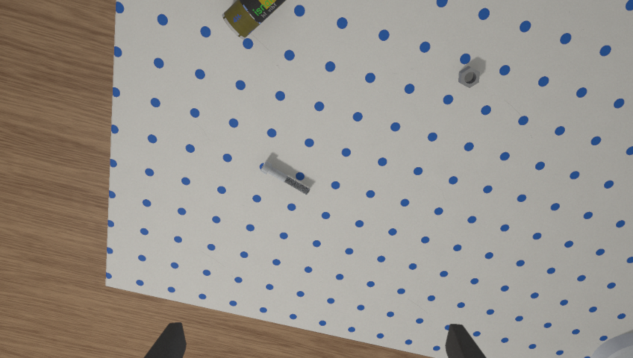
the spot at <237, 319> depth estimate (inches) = 53.2
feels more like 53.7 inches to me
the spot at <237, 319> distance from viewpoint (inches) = 53.2
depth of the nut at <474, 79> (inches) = 13.9
